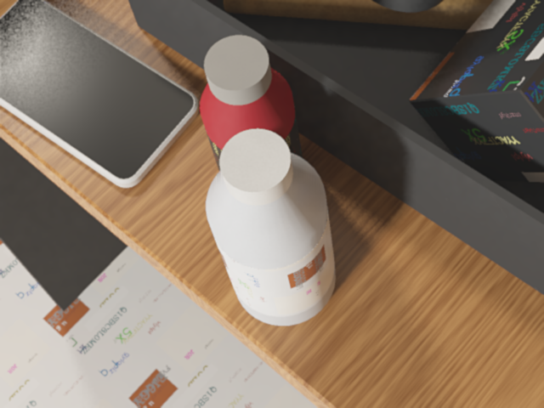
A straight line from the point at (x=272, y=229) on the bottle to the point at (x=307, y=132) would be 14.5 cm long.
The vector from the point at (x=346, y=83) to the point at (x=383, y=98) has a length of 2.4 cm.
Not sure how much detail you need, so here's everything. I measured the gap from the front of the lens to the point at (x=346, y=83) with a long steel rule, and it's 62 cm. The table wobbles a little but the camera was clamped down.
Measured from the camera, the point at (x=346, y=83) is 62 cm away.
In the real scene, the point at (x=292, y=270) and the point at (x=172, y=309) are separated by 107.3 cm, point to point.
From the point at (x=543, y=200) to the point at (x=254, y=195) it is 20.5 cm.
